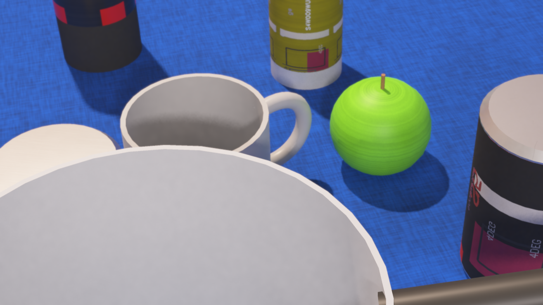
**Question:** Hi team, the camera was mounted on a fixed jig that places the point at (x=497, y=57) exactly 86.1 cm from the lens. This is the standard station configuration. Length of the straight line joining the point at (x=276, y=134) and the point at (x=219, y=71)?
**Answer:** 10.6 cm

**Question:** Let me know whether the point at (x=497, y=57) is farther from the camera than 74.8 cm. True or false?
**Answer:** true

